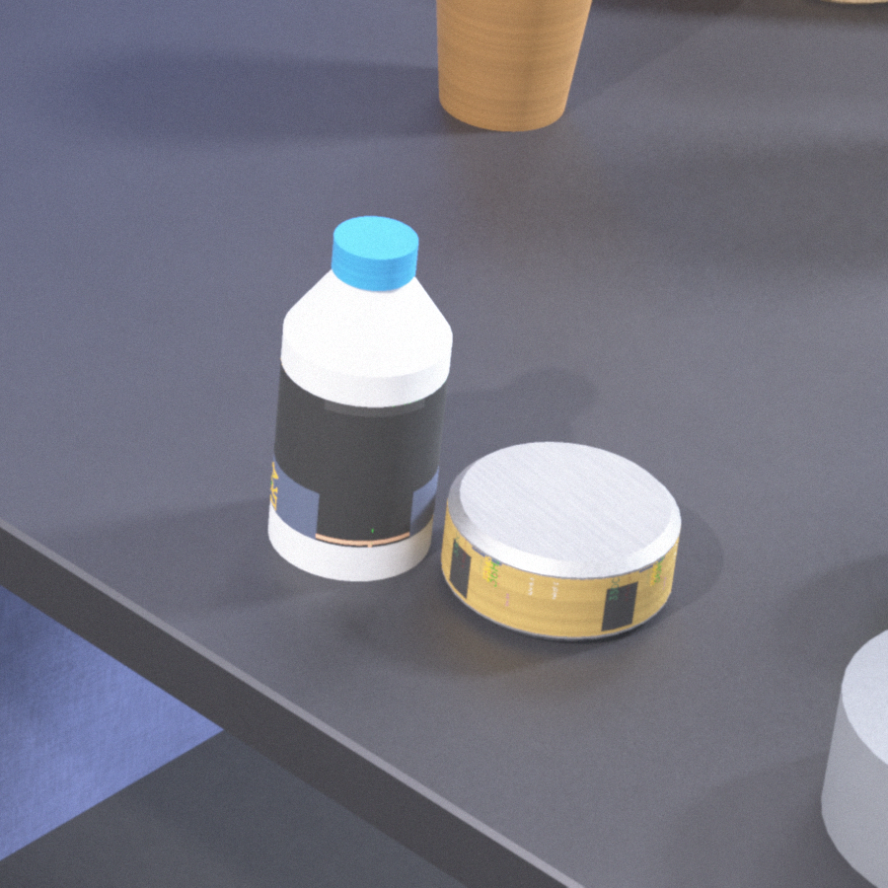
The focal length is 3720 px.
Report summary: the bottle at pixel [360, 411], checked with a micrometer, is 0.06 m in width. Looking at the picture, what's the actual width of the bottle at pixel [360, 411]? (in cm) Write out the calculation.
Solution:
True span = 6.0 cm (your figure)
Answer: 6.0 cm
